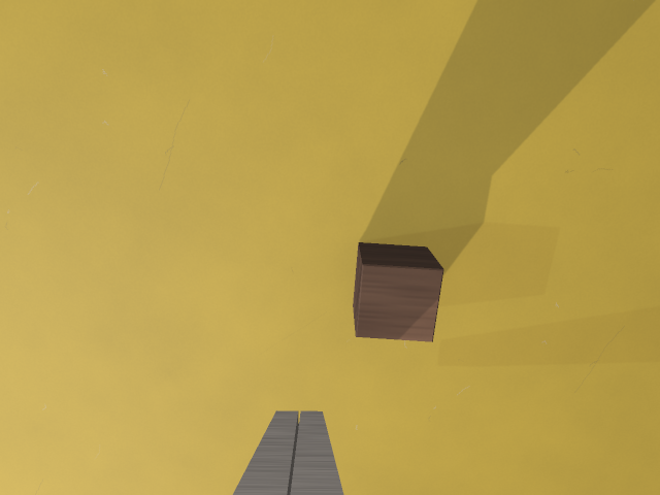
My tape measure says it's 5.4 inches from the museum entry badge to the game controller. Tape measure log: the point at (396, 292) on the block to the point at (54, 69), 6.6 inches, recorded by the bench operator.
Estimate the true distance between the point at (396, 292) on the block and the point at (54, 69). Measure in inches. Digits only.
6.6

